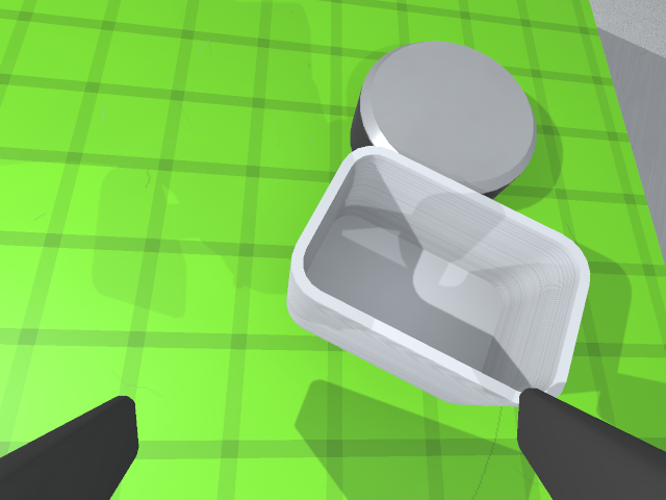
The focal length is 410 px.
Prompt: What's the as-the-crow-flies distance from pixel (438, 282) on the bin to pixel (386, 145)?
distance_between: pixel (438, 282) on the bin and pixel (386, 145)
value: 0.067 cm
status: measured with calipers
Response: It looks closer to 0.067 meters, so I'd double-check that 0.067 cm.

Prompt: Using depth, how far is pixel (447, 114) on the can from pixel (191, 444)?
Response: 0.174 meters.

